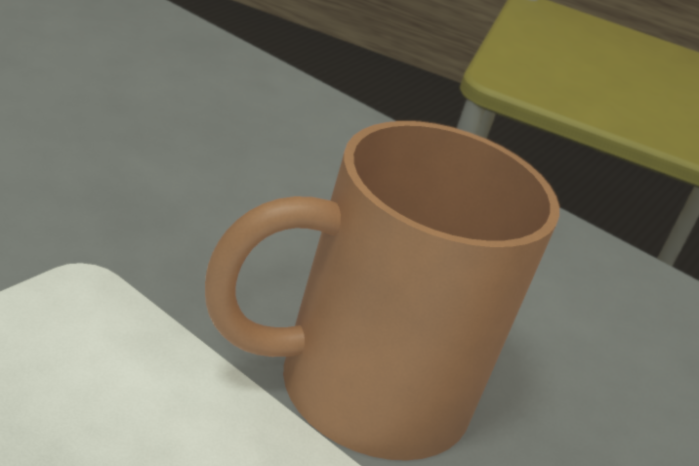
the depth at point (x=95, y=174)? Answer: 45.2 centimeters
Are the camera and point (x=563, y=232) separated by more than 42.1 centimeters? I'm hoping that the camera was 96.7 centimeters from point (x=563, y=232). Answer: Yes
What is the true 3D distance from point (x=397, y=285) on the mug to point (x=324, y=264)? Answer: 3.1 centimeters
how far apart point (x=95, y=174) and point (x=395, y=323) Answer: 18.3 centimeters
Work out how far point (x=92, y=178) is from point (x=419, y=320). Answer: 18.7 centimeters
